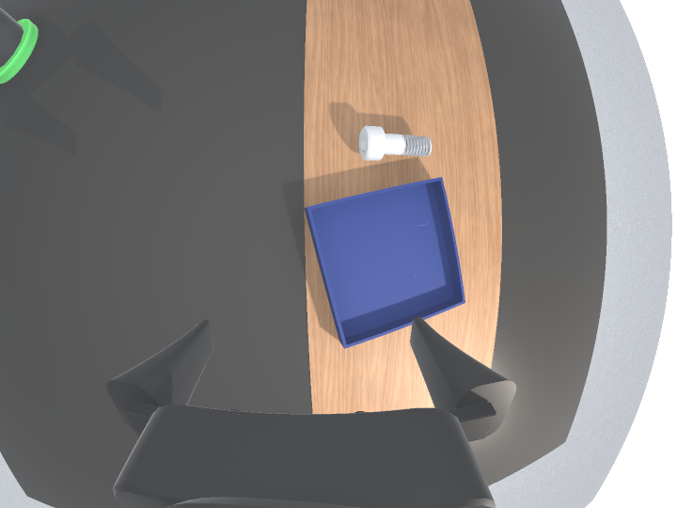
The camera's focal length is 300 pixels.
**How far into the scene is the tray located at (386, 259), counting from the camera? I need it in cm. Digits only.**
27.5

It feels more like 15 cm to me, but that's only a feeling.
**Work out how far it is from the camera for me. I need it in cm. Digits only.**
27.5

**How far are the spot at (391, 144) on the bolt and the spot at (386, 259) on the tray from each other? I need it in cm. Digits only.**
10.4

